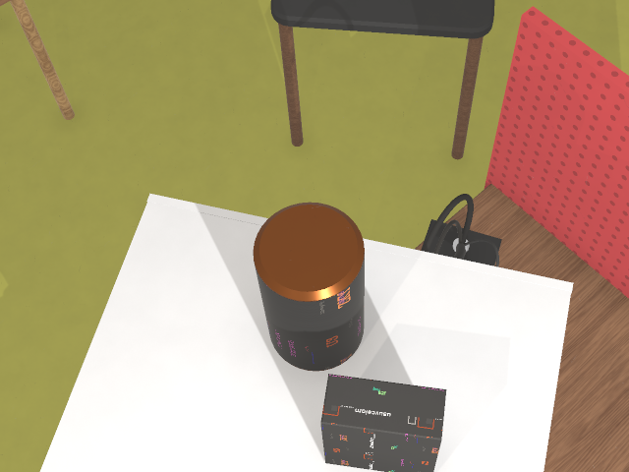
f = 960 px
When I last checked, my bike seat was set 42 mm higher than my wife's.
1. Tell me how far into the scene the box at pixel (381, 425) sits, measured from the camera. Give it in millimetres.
Around 548 mm.
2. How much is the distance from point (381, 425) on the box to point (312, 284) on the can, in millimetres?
About 89 mm, straight-line.
